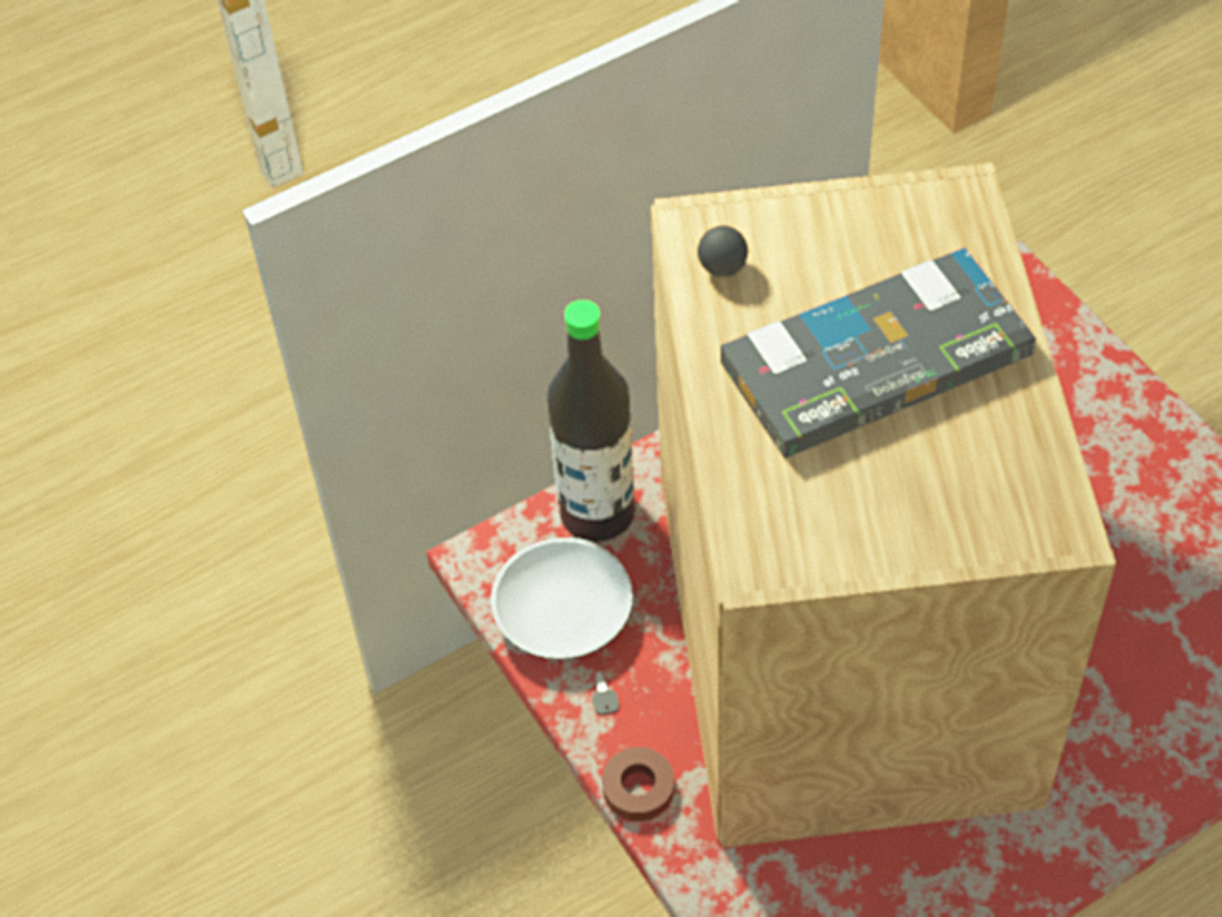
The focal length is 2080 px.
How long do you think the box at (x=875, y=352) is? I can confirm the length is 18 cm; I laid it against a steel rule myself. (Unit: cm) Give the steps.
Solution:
True span ~ 18.0 cm (given)
There's nothing to calculate: the length is 18.0 cm.
